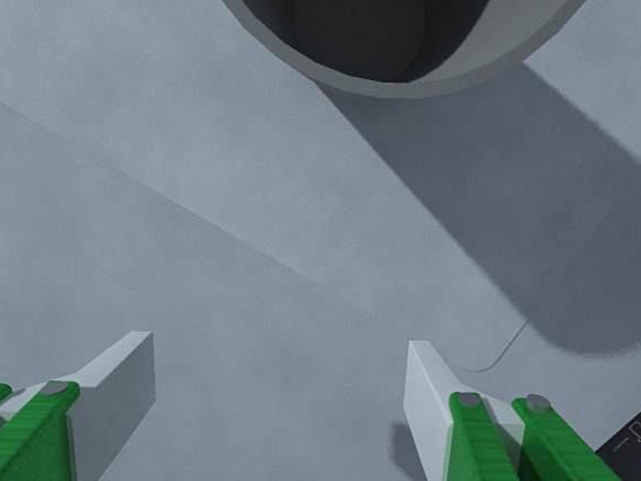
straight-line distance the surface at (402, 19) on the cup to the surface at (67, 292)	20.2 cm
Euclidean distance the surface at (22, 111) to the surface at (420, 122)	17.8 cm
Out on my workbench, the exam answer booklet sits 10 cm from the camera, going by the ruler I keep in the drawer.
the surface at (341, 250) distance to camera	18.3 cm
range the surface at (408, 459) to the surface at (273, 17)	22.4 cm
